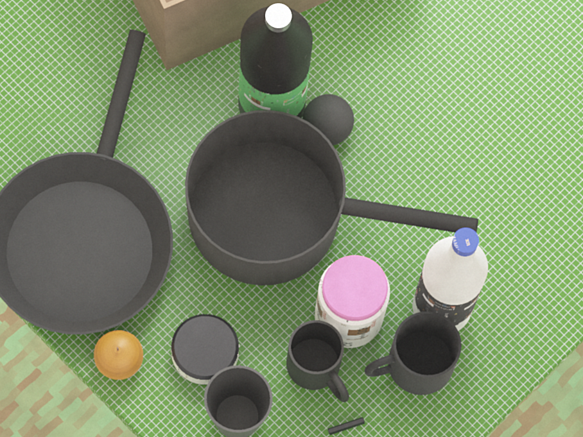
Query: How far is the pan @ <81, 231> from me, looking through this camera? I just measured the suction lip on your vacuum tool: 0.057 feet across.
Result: 10.4 feet
